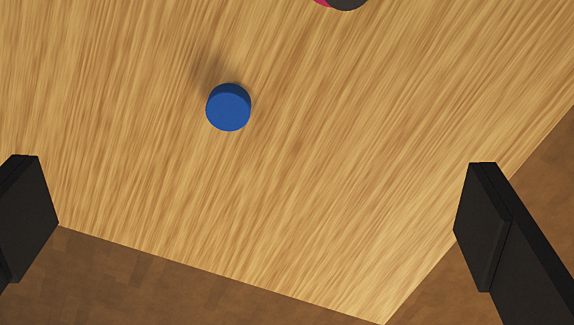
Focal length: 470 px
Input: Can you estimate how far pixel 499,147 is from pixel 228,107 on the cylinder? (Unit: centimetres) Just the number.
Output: 29.5
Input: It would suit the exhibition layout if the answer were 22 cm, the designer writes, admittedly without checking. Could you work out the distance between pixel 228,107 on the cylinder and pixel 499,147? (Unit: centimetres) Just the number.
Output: 29.5
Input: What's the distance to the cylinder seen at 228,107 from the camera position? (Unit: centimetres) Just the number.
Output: 46.6
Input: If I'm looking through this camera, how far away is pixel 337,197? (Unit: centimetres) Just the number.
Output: 55.3
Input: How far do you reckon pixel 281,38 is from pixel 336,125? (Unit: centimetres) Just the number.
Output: 11
